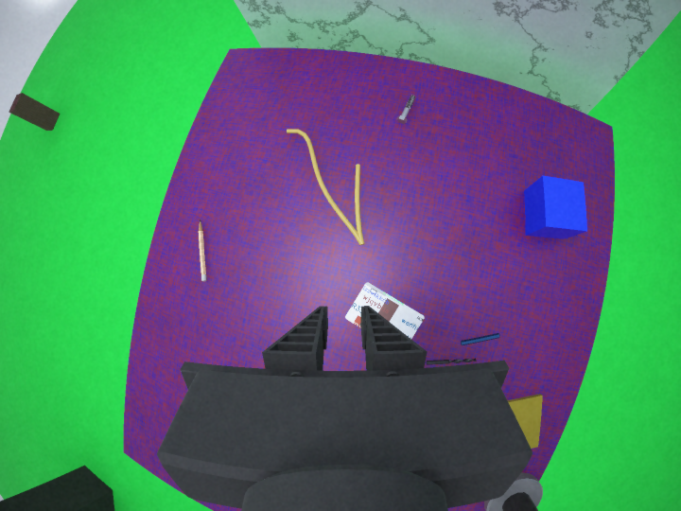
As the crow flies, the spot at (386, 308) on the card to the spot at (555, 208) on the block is 0.242 meters.
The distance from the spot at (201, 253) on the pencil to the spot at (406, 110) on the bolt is 0.356 meters.
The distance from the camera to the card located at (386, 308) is 0.383 meters.
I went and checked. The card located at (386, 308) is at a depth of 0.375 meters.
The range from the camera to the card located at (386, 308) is 0.375 meters.
